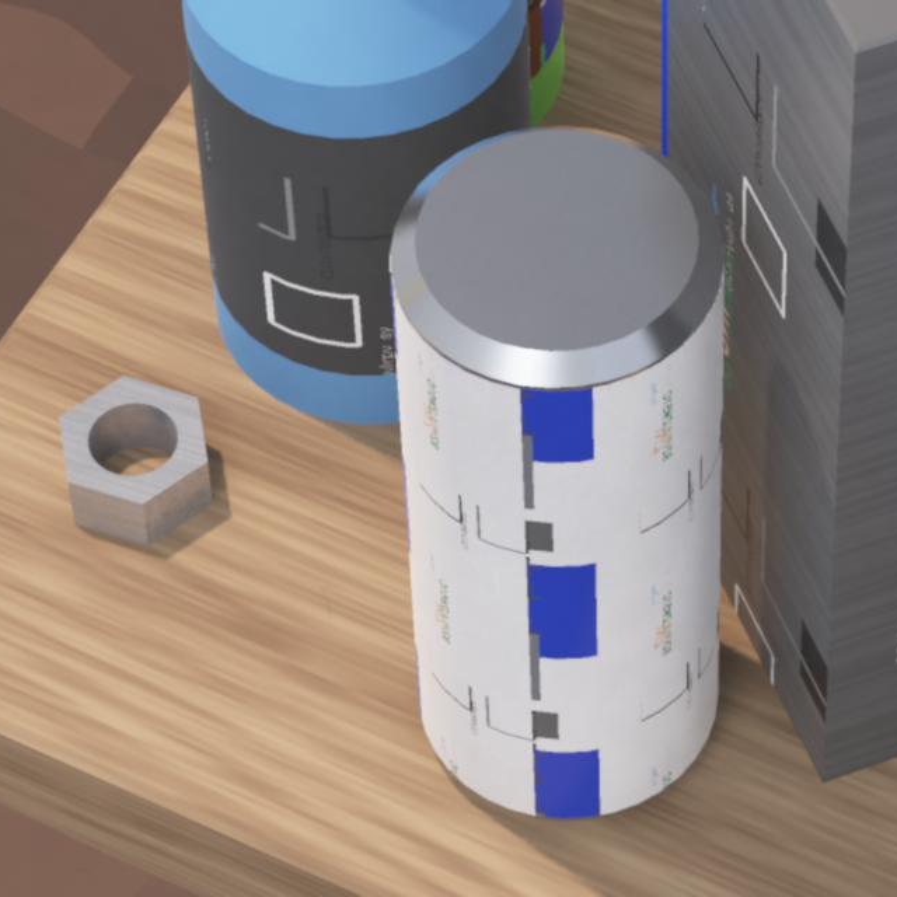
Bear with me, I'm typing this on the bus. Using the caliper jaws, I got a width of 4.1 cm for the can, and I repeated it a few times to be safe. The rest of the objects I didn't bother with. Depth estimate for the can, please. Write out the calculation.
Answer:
Actual span = 4.1 cm (as stated)
Edge pixels: (406, 480), (721, 466)
Span in the image = √((721 - 406)² + (480 - 466)²) = 315 px
Focal length ≈ 5270 px
Distance = focal length × actual span / span in the image = 5270 × 4.1 / 315 = 68.6 cm
